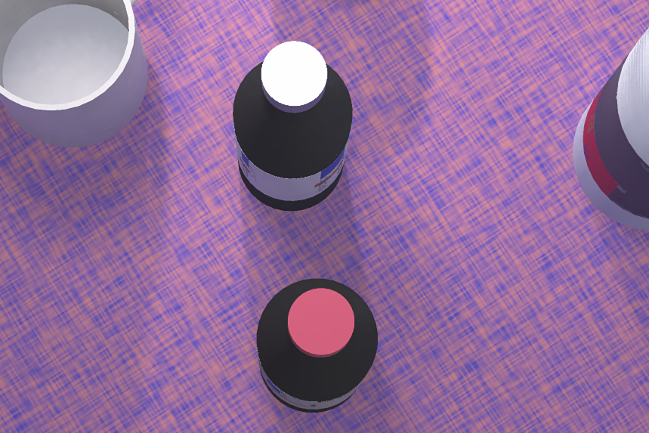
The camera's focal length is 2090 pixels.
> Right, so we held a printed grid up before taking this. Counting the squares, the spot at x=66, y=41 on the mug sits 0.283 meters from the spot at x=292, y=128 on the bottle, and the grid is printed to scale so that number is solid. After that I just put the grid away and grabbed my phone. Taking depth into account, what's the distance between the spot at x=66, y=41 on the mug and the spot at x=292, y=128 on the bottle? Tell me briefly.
That's given as 0.283 meters.
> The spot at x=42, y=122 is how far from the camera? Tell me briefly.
Depth: 1.35 meters.
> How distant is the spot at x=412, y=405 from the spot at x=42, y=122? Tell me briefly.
0.316 meters
